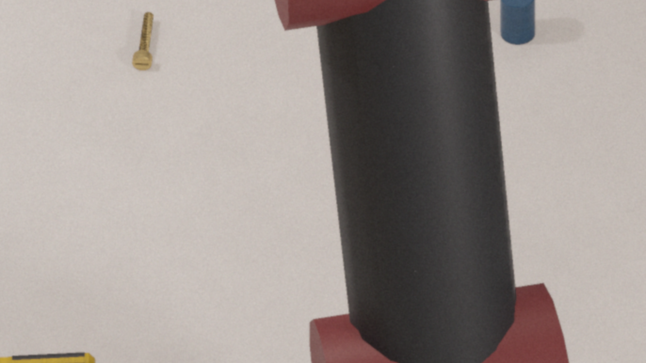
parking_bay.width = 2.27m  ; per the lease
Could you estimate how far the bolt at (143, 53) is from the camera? 2.22m.
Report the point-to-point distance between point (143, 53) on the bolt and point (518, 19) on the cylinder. 0.22m.
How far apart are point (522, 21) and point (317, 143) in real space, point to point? 0.14m.
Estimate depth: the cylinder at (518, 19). 2.21m.
